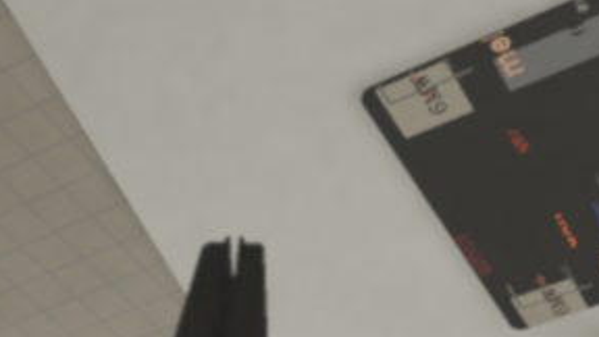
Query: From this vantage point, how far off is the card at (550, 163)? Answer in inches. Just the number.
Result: 7.9
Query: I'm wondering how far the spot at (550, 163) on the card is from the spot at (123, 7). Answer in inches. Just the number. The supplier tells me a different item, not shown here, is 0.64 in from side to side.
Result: 3.7
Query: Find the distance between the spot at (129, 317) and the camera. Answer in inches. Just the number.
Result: 9.4
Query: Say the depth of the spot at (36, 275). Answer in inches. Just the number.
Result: 9
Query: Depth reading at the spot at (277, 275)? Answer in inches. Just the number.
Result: 8.9
